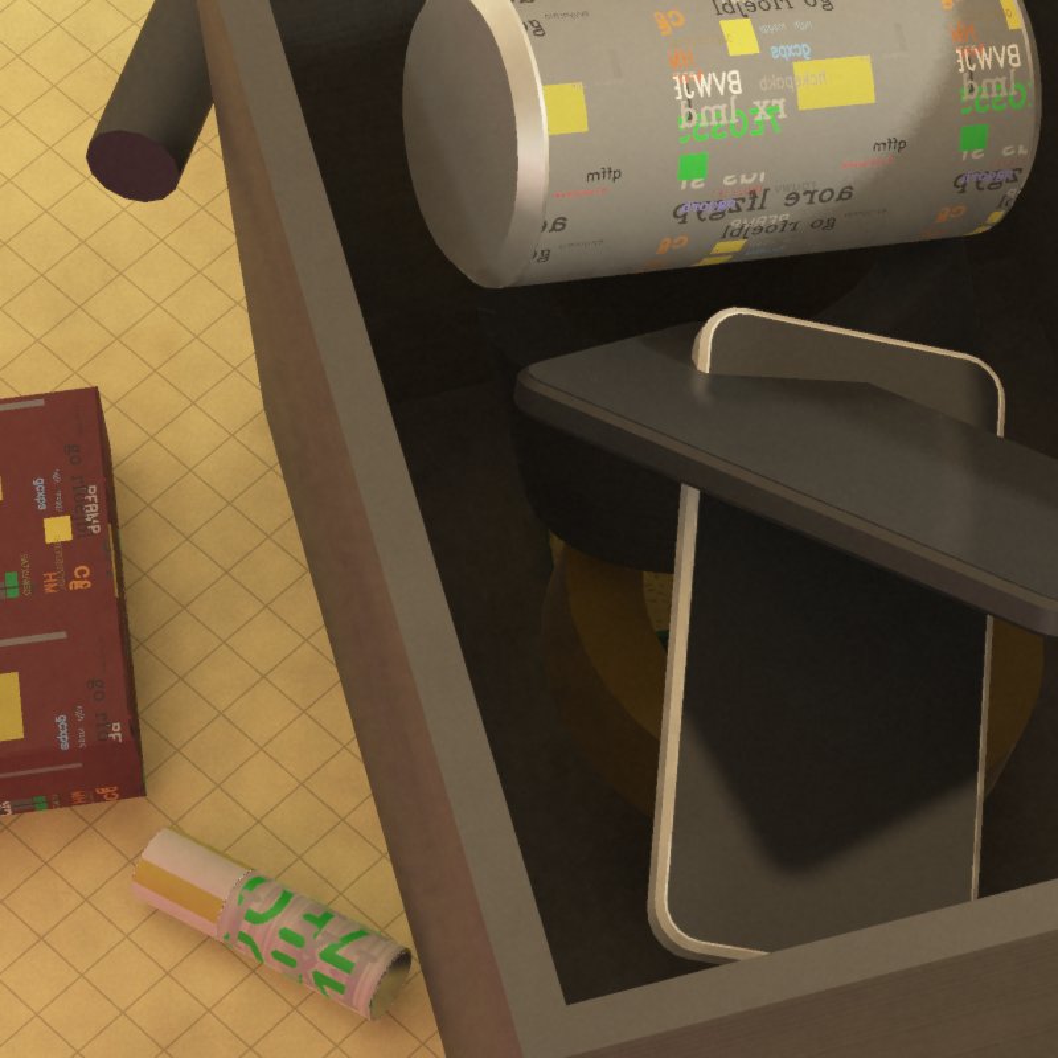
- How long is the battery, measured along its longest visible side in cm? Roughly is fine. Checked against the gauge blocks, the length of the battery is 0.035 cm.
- Roughly 7 cm. The 0.035 cm figure must have the wrong number or unit.
